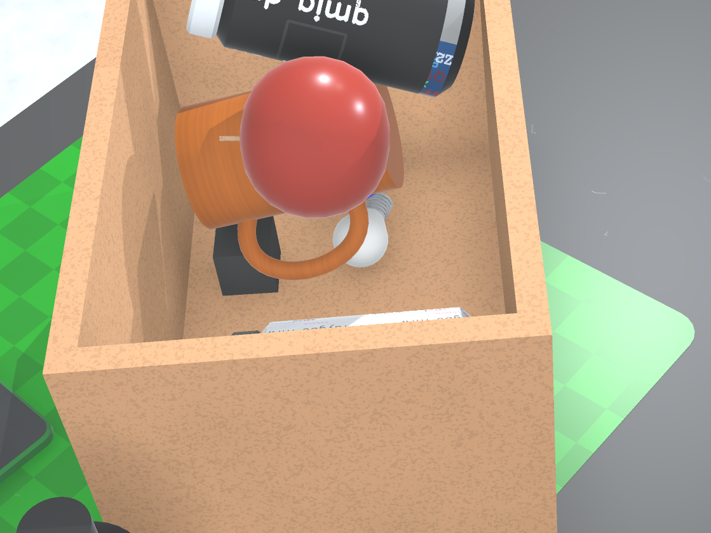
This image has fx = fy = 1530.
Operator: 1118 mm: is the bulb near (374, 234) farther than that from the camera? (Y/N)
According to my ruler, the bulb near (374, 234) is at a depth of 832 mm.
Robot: N
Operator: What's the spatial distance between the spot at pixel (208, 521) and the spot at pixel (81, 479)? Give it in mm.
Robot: 123
